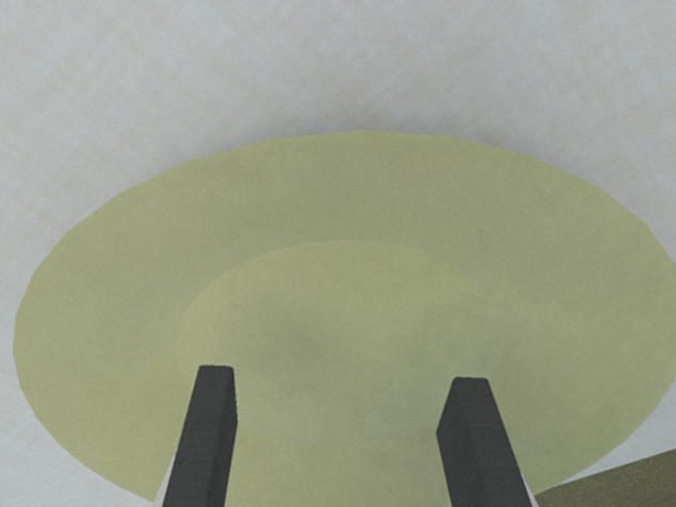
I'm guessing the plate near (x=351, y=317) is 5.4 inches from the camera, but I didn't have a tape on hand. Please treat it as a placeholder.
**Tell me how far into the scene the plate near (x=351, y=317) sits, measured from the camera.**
The scene depth at the plate near (x=351, y=317) is 6.4 inches.

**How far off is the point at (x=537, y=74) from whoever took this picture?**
The scene depth at the point at (x=537, y=74) is 4.6 inches.

